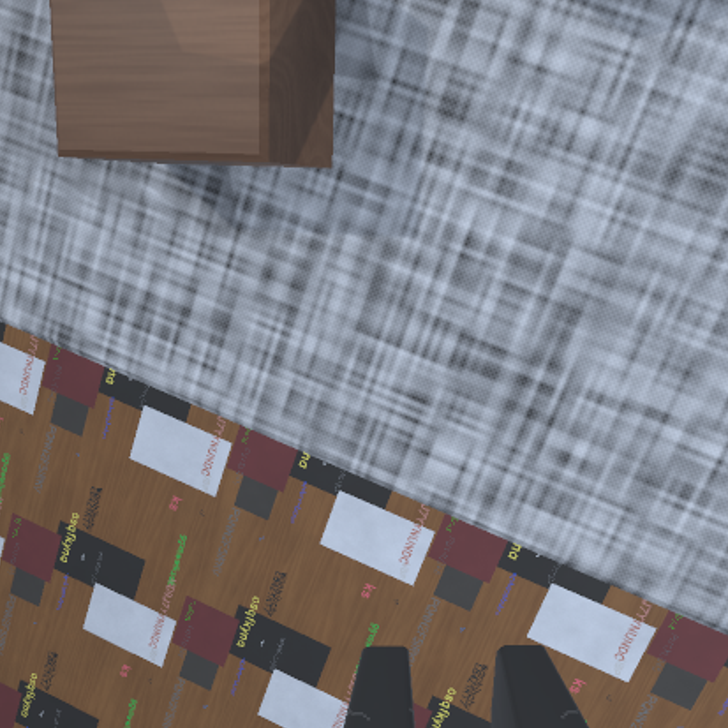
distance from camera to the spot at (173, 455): 95 centimeters
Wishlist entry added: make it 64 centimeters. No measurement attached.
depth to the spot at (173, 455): 95 centimeters
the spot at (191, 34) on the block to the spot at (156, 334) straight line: 7 centimeters
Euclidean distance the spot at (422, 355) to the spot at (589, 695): 85 centimeters
